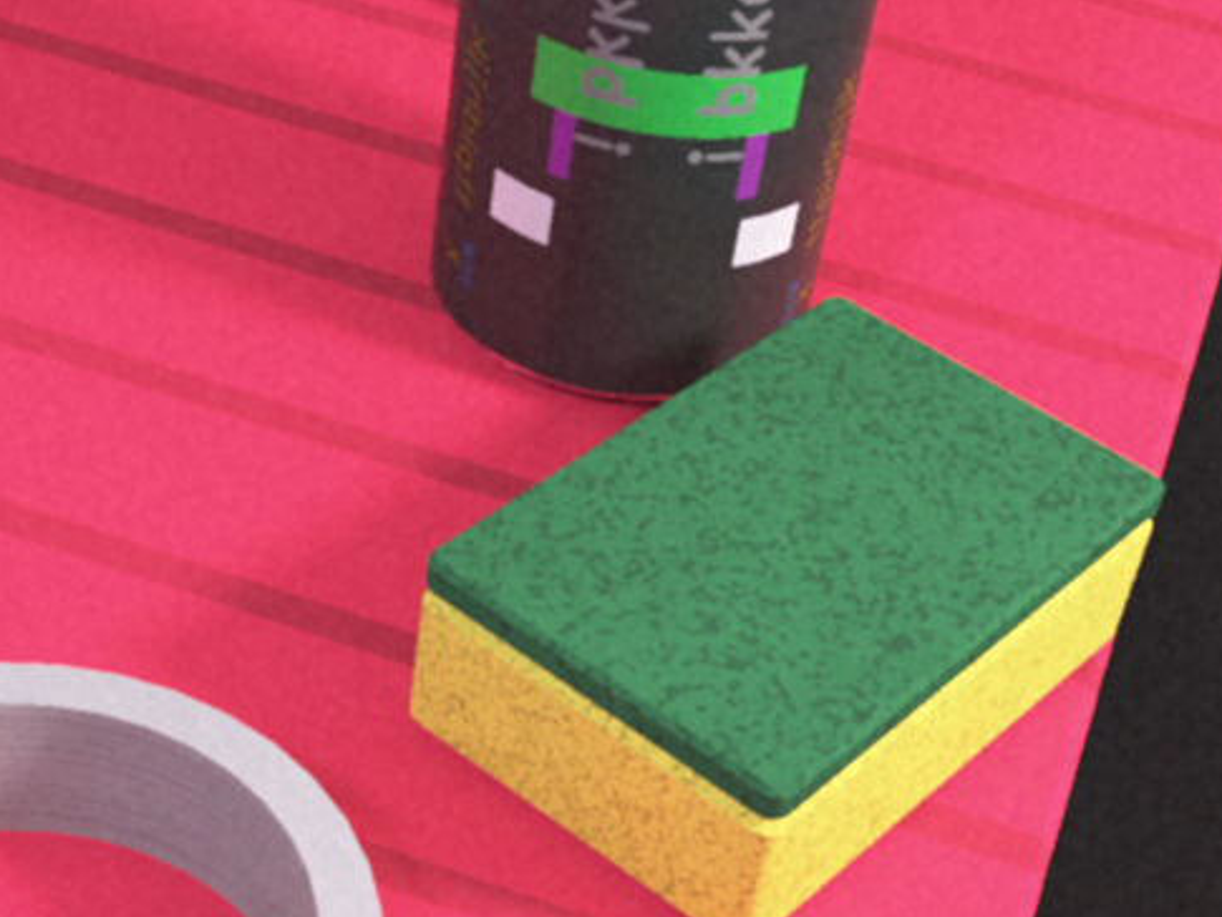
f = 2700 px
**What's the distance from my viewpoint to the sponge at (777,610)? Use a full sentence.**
The distance between the lens and the sponge at (777,610) is 14.5 inches.

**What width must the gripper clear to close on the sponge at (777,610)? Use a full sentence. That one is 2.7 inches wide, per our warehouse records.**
The width of the sponge at (777,610) is 2.7 inches.

